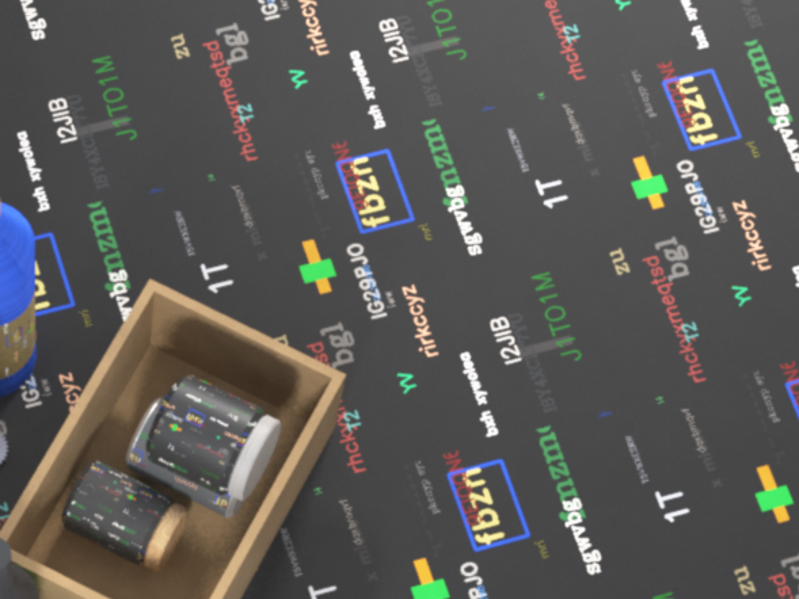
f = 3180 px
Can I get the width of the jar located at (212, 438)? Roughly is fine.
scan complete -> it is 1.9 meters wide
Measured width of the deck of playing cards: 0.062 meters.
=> About 0.1 meters, going by the photo. Is 1.9 meters a typo?
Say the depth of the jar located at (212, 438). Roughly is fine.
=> ~2.8 meters
